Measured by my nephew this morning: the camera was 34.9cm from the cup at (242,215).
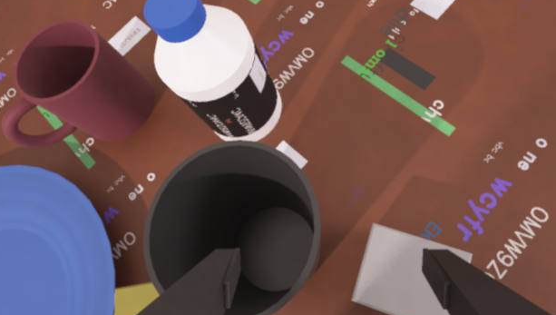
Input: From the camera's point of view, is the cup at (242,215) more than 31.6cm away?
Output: Yes.
